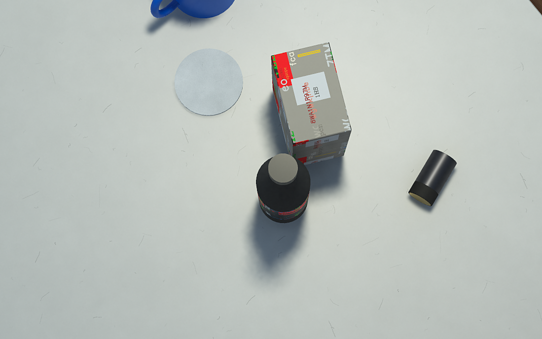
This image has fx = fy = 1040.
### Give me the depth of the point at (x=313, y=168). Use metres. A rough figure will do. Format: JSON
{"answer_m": 1.29}

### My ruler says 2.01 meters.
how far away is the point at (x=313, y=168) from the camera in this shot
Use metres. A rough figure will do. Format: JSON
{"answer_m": 2.01}

